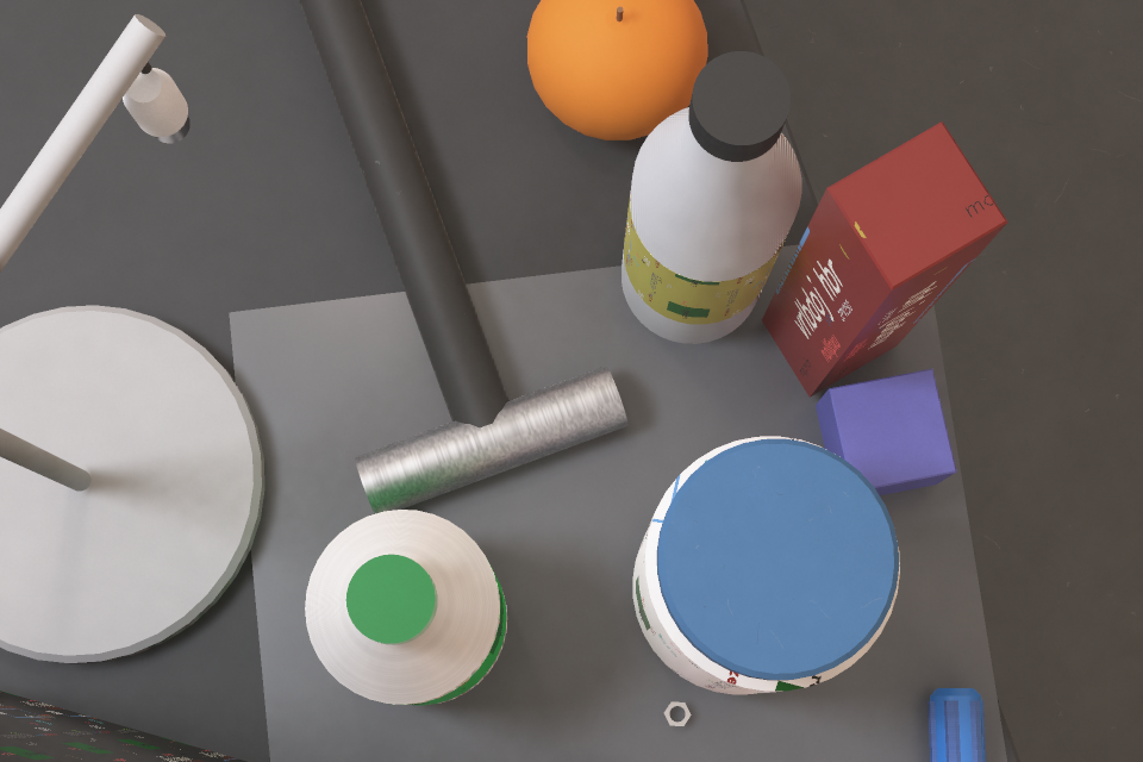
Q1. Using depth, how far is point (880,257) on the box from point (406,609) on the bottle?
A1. 19.6 centimetres

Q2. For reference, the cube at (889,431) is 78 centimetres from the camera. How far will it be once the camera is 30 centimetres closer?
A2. 48 centimetres

